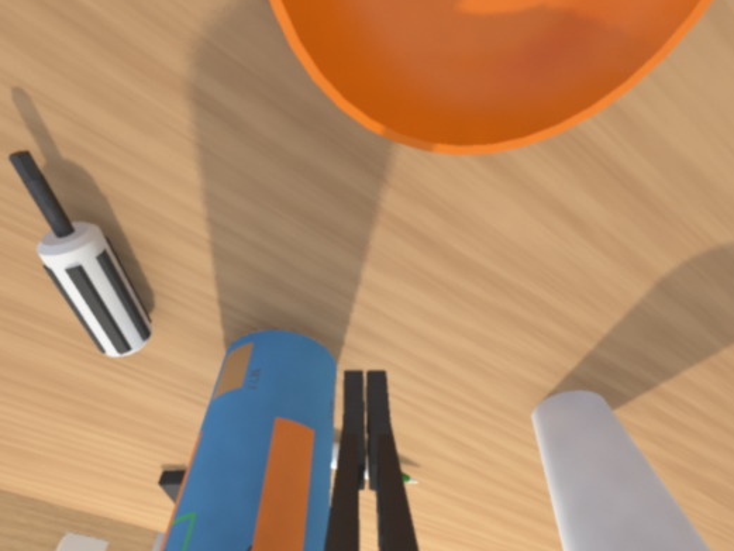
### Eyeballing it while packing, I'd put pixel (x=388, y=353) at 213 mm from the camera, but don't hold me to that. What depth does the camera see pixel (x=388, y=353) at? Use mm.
241 mm.

